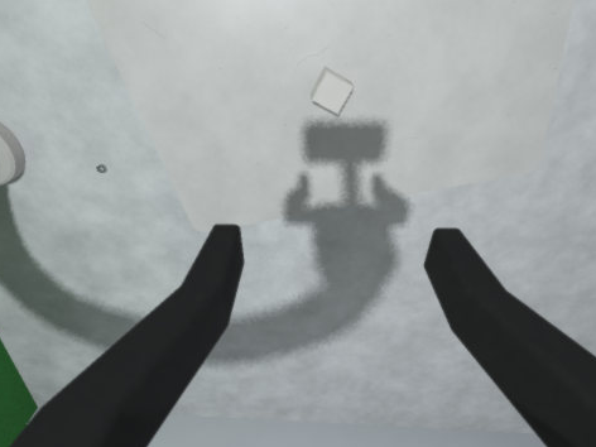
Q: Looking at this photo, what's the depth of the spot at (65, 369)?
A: 66.1 cm.
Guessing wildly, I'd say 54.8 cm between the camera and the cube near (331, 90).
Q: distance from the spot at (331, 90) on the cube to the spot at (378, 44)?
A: 7.3 cm.
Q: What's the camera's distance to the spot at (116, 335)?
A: 60.4 cm.
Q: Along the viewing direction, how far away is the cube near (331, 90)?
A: 33.9 cm.
